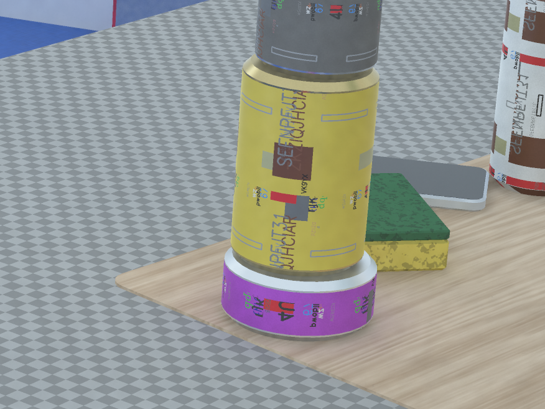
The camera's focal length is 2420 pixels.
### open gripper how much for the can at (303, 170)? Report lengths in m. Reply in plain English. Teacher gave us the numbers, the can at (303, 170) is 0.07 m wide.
0.07 m

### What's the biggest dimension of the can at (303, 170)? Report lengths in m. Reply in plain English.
0.11 m end to end.

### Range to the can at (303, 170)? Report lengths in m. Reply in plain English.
That's 1.23 m.

